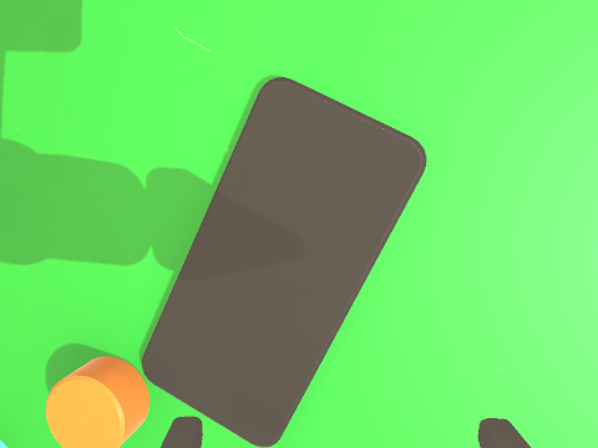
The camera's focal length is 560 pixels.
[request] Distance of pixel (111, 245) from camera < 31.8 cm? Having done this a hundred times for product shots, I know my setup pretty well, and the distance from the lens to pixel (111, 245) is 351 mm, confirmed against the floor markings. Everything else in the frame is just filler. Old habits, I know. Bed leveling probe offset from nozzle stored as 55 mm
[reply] no
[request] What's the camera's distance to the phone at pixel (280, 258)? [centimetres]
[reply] 31.5 cm
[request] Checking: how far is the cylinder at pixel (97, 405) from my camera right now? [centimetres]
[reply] 32.9 cm
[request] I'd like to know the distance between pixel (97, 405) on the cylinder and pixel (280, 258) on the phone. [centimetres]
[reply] 14.2 cm
